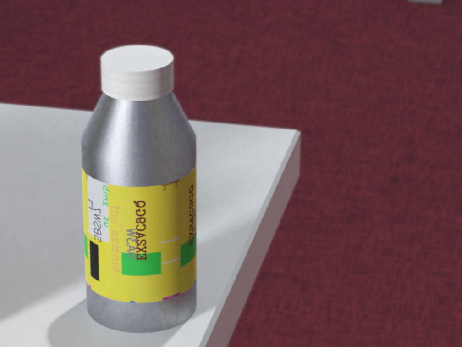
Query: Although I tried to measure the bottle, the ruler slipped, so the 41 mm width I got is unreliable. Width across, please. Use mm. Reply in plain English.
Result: The bottle: about 48 mm.
